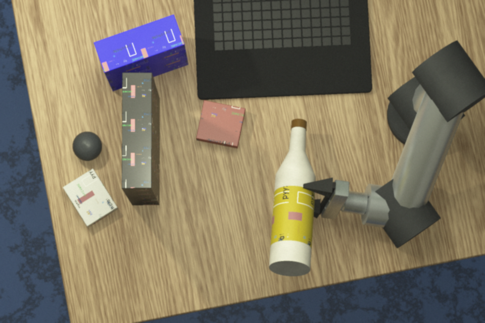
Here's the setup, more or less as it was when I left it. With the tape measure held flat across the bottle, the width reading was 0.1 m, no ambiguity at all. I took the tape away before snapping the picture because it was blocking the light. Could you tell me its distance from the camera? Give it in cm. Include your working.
Physical span: about 10.0 cm (from the question)
Edge pixels: (273, 196), (314, 198)
Span in the image = sqrt((314 - 273)^2 + (198 - 196)^2) = 41 px
Focal length: about 1780 px
Distance from the camera = focal length * physical span / span in the image = 1780 * 10.0 / 41 = 434.1 cm
